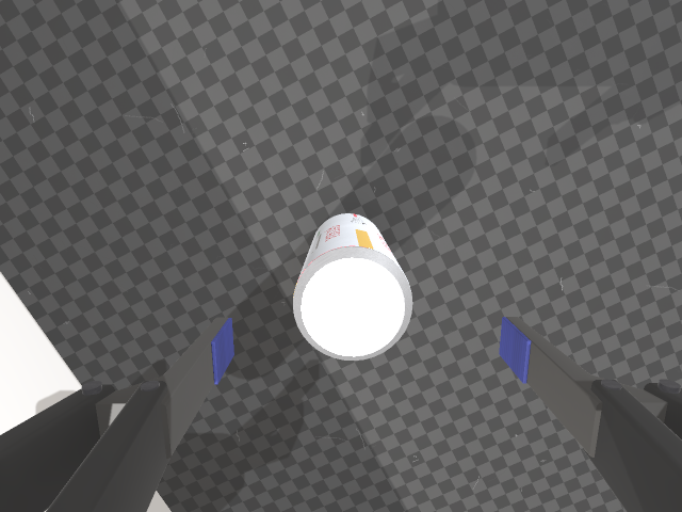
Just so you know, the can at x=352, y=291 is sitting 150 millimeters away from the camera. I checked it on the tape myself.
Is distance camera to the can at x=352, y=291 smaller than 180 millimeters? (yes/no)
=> Yes
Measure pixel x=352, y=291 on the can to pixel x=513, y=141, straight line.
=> Approximately 163 millimeters
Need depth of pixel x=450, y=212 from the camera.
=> Approximately 258 millimeters
